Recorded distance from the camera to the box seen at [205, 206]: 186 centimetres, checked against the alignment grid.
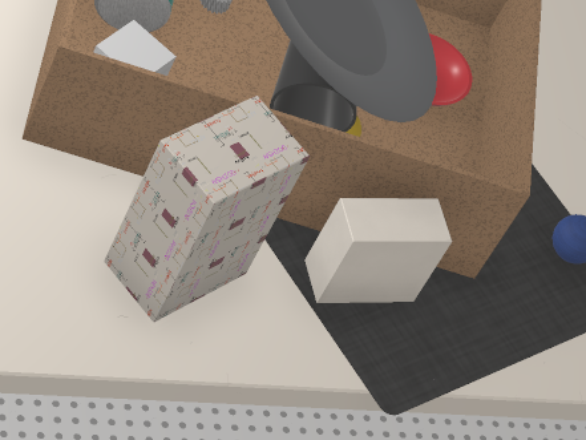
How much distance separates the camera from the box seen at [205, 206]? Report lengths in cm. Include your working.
Depth ≈ 186.0 cm (given)
There's nothing to calculate: the depth is 186.0 cm.
